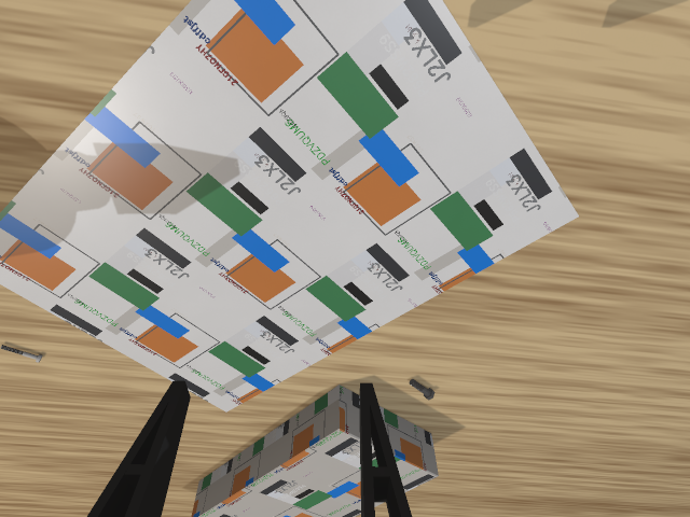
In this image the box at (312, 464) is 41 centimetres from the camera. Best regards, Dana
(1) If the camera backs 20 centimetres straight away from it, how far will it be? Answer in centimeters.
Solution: 61 centimetres.
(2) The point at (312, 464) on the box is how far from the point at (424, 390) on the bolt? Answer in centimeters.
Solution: 11.5 centimetres.
